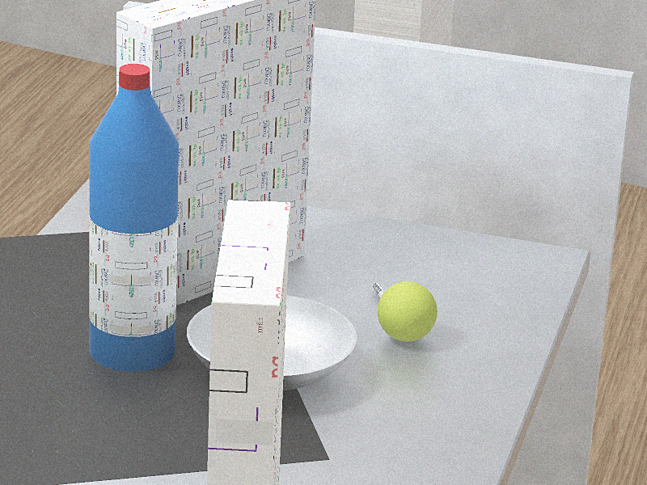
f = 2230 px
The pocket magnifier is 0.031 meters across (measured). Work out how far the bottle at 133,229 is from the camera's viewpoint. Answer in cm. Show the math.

Actual size ≈ 8.7 cm
Edge pixels: (89, 217), (177, 217)
Apparent size = 177 - 89 = 88 px
Depth = focal length · actual size / apparent size = 2230 · 8.7 / 88 = 220.5 cm
